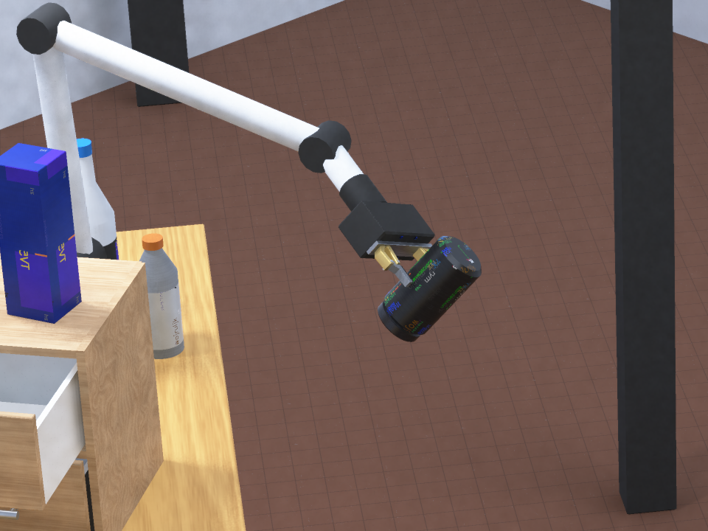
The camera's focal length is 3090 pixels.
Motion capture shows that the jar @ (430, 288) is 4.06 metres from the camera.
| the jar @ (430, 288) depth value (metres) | 4.06 |
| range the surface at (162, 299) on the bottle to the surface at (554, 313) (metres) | 2.11 |
